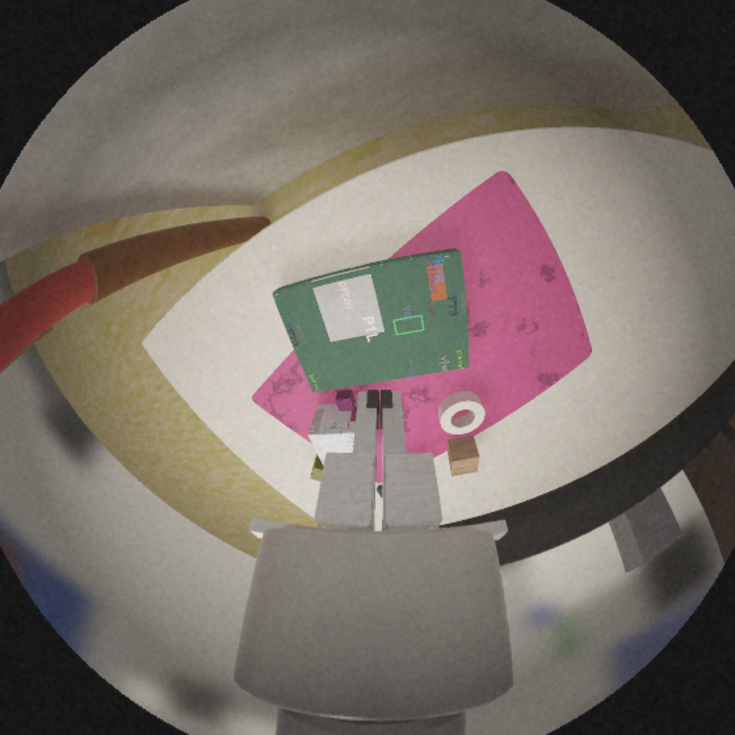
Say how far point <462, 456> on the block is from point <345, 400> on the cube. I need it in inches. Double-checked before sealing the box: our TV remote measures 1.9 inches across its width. Measured point to point, point <462, 456> on the block and point <345, 400> on the cube are 7 inches apart.
